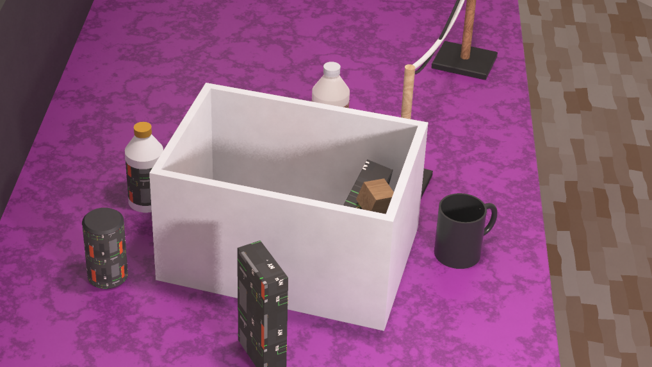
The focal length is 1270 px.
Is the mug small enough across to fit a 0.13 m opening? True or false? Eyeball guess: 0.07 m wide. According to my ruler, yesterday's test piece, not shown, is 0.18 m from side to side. true
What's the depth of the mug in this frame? In camera coordinates, the mug has a depth of 2.04 m.
